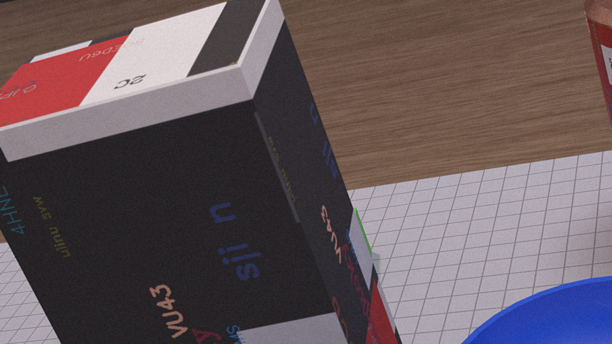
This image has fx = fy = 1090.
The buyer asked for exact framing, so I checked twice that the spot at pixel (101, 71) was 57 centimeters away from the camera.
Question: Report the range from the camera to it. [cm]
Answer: 57 centimeters.

